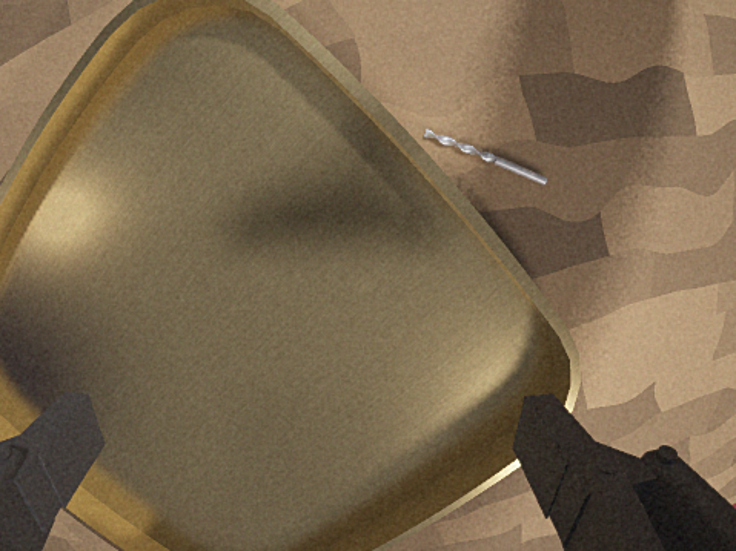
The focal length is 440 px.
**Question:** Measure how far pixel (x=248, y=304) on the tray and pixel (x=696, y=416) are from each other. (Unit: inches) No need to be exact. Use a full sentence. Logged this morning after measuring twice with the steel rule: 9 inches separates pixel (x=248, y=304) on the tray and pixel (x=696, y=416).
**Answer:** The segment joining pixel (x=248, y=304) on the tray and pixel (x=696, y=416) has a length of 9 inches.

